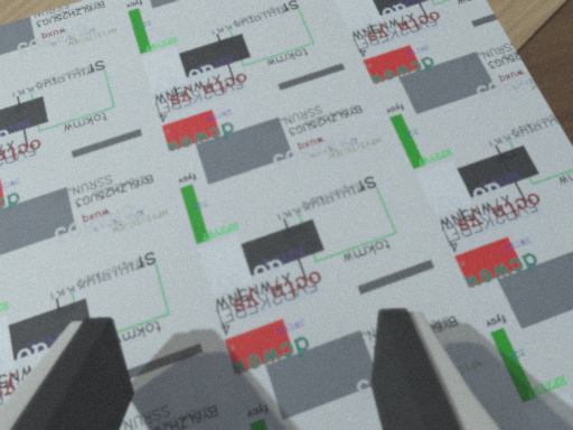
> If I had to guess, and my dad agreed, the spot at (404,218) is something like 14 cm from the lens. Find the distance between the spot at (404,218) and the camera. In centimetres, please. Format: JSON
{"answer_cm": 11.7}
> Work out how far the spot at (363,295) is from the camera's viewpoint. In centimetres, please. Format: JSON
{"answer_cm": 11.1}
